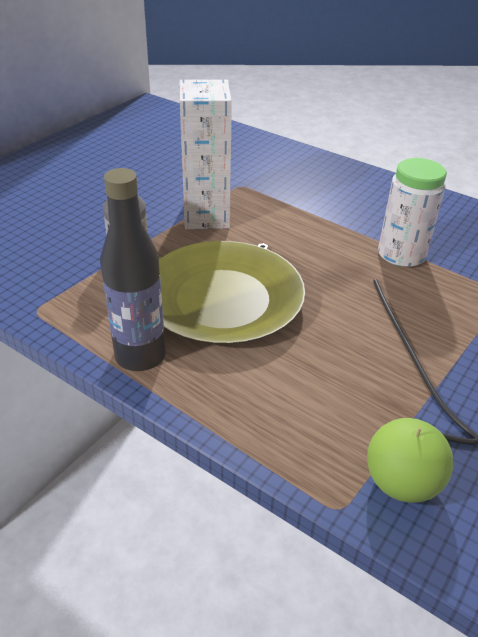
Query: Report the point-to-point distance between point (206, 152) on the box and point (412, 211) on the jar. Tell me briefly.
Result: Roughly 28.9 cm in a straight line.
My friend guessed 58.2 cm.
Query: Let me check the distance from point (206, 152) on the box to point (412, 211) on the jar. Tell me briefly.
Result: About 28.9 cm, straight-line.
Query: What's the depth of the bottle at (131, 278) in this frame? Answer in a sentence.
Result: It's 62.1 cm away.
